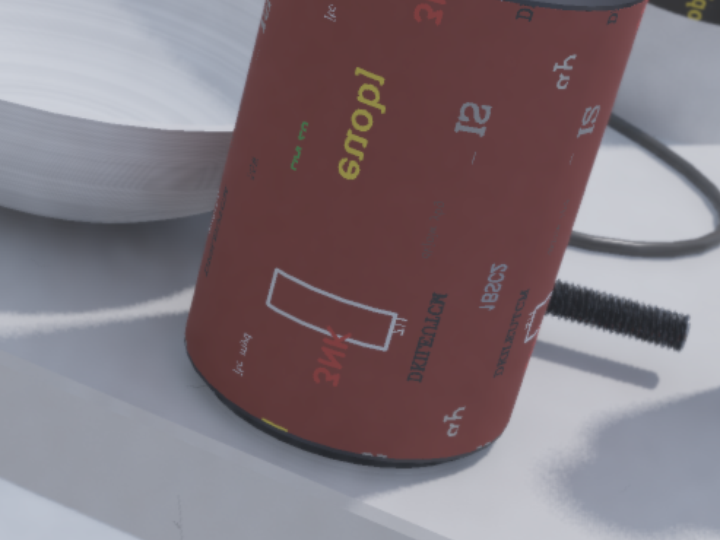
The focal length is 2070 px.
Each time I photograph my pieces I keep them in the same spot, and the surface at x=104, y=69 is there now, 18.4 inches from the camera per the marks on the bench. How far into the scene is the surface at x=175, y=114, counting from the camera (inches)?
~18.1 inches

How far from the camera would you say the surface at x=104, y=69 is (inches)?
18.4 inches

